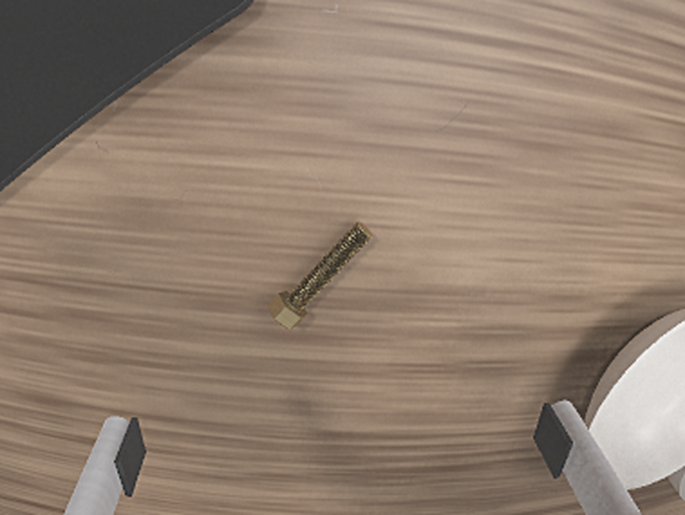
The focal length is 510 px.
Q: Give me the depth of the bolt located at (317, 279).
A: Roughly 18.4 cm
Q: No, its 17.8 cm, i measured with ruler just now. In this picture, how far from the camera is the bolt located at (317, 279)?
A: 17.8 cm
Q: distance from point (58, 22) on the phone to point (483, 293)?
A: Roughly 18.2 cm
